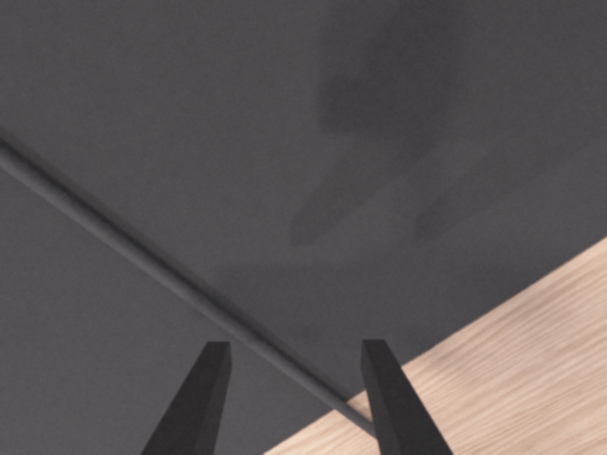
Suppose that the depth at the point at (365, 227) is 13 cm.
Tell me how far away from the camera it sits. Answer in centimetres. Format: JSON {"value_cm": 13}
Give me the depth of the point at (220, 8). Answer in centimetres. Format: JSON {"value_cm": 9.9}
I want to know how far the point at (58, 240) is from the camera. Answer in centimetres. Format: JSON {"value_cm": 12.3}
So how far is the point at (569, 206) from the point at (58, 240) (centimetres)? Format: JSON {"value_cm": 20.2}
